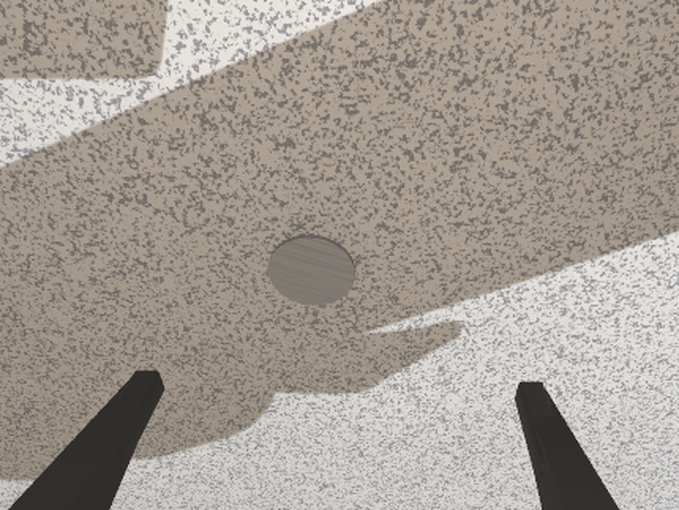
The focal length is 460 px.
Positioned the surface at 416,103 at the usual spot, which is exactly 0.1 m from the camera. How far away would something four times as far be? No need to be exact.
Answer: 0.4 m
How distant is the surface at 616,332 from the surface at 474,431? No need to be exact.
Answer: 0.07 m
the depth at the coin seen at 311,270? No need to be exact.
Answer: 0.13 m
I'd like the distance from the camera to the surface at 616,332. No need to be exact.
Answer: 0.14 m
